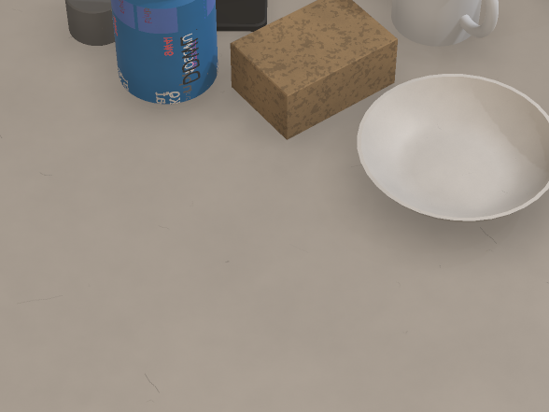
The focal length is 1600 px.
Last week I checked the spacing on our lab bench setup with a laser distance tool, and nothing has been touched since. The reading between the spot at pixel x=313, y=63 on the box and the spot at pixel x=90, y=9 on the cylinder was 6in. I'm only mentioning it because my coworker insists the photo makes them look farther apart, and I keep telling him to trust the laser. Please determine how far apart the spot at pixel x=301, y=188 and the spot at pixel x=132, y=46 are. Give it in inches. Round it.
~5in
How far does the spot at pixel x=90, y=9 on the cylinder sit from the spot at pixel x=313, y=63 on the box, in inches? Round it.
6in
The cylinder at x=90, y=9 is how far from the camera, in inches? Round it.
~40in
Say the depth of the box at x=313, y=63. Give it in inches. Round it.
~38in
